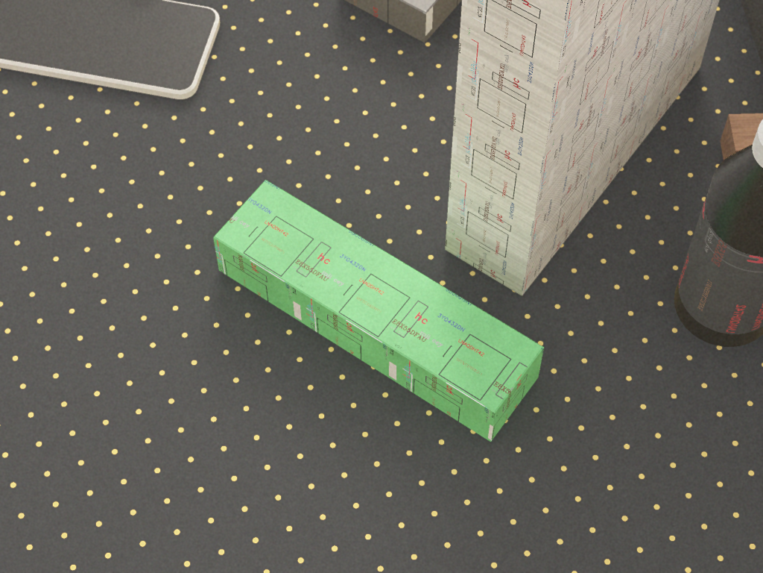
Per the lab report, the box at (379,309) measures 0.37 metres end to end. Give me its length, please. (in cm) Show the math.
Actual size ≈ 37.0 cm (as stated)
There's nothing to calculate: the length is 37.0 cm.
